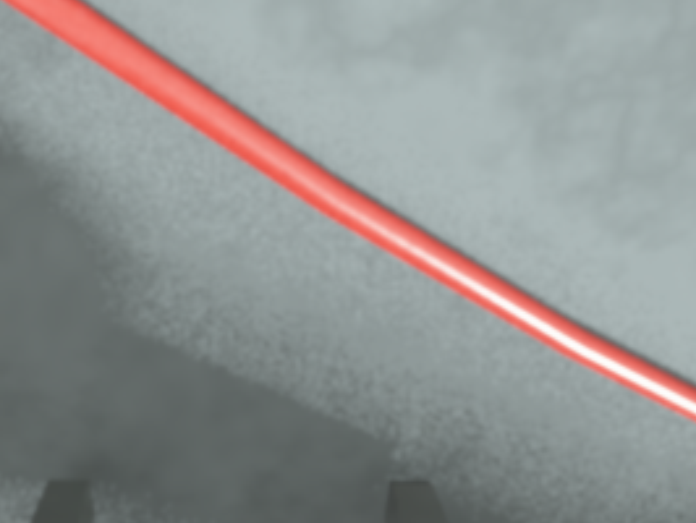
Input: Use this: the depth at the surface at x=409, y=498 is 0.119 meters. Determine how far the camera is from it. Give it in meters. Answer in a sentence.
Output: The camera is separated from the surface at x=409, y=498 by 0.119 meters.
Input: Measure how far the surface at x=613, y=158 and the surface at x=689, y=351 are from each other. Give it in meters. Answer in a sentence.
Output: Between the surface at x=613, y=158 and the surface at x=689, y=351, the distance is 0.039 meters.
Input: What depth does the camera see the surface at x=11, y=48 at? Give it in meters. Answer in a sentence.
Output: The distance between the lens and the surface at x=11, y=48 is 0.074 meters.
